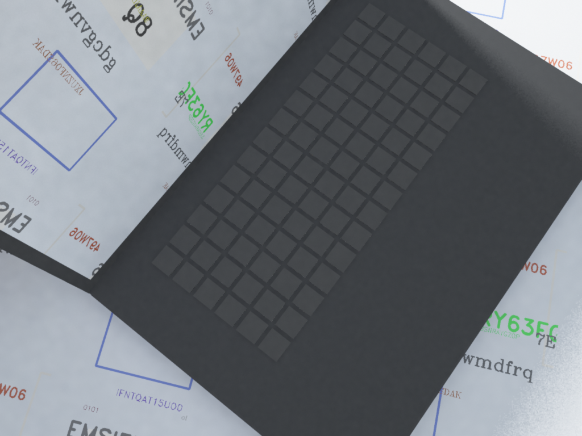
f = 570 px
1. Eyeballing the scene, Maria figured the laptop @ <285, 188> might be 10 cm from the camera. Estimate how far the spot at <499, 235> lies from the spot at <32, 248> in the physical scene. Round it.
~31 cm
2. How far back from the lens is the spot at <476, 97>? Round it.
~43 cm
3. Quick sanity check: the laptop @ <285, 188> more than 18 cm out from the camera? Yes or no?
yes
